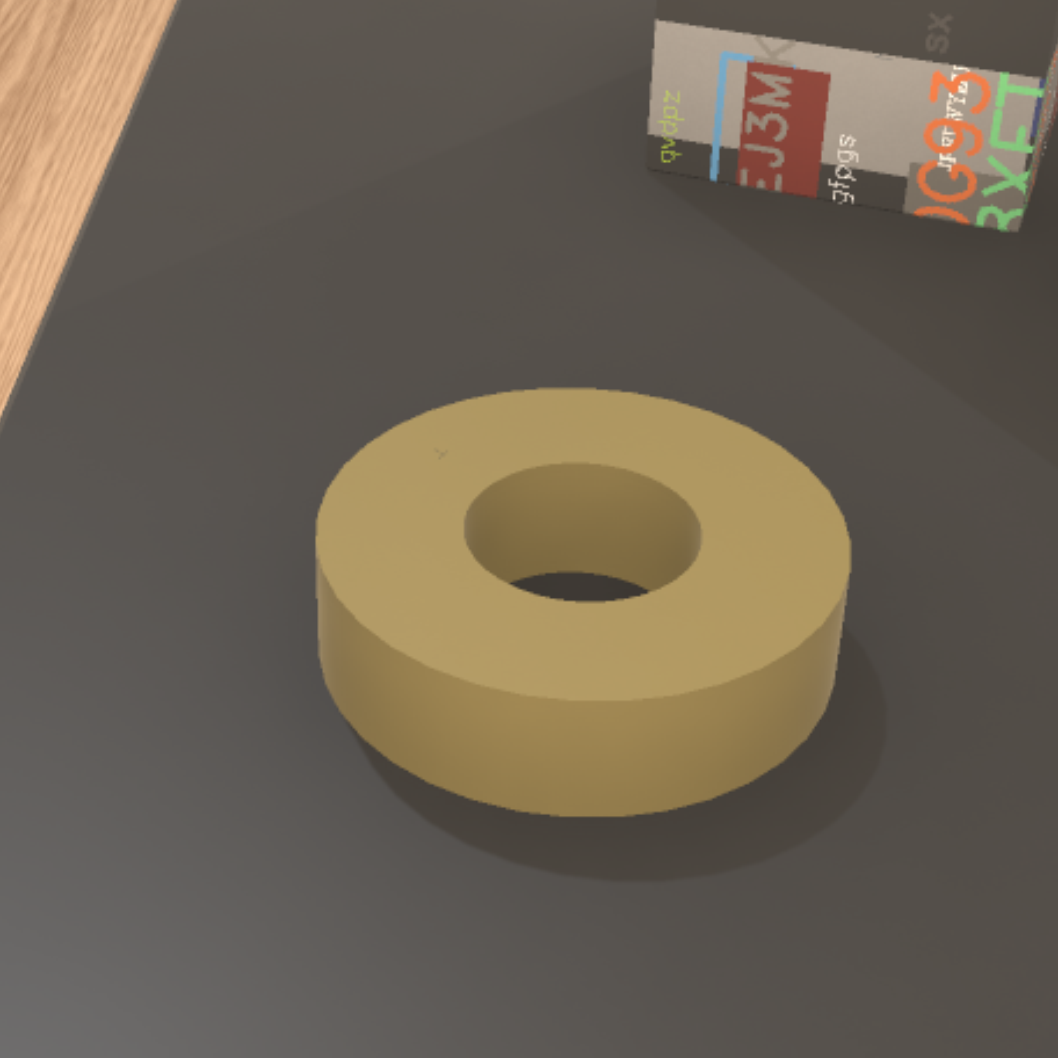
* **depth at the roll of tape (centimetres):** 27.5
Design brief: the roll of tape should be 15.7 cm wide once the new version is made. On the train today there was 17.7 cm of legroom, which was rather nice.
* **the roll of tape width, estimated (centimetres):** 6.8
